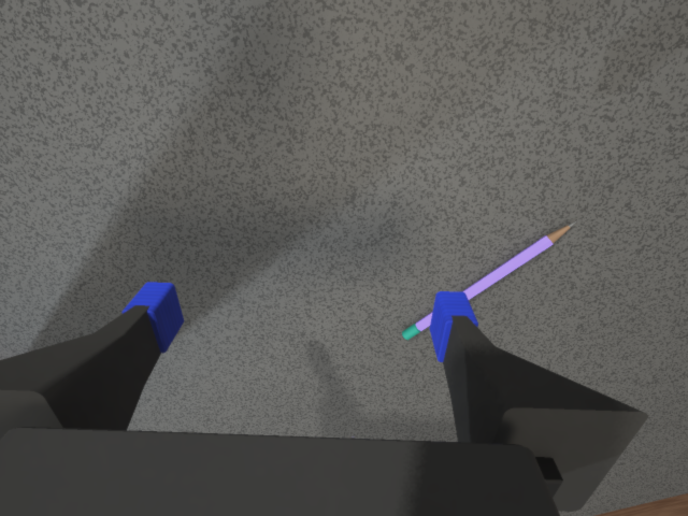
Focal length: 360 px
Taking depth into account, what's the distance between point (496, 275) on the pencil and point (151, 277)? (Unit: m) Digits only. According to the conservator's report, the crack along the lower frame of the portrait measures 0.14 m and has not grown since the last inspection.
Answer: 0.226
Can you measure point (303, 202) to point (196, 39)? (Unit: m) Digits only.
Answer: 0.093
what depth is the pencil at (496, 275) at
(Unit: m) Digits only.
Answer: 0.231
